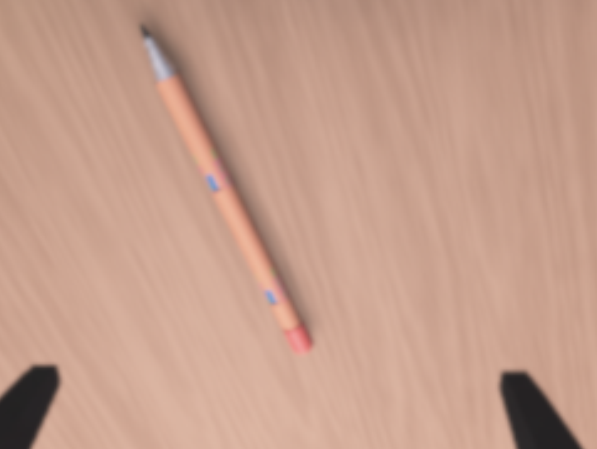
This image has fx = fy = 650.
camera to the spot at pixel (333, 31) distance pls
Approximately 21.1 centimeters

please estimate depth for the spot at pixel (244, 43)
Approximately 21.3 centimeters

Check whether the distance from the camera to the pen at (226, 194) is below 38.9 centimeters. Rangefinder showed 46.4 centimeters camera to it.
No

